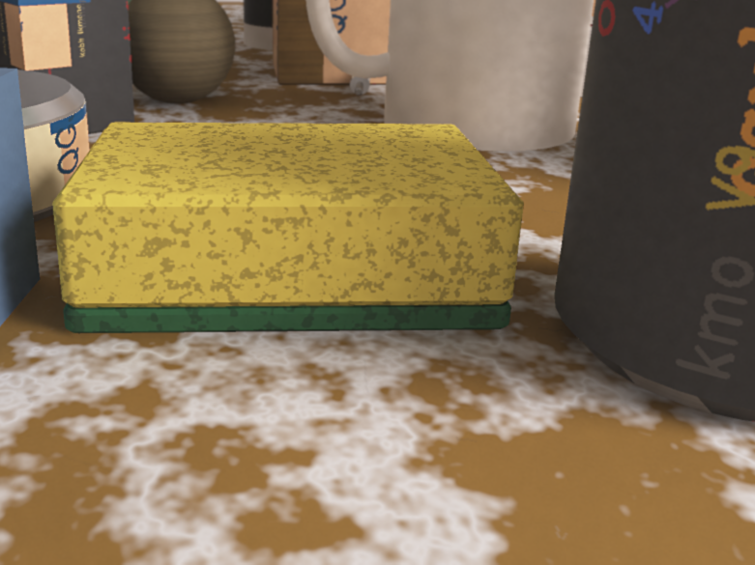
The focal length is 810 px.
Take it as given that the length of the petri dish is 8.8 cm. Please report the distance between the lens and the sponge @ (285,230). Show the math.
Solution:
Real size ≈ 10.0 cm
Opposite edges: (55, 227), (520, 227)
Size in pixels = 520 − 55 = 465 px
Distance = focal length × real size ÷ size in pixels = 810 × 10.0 ÷ 465 = 17.4 cm
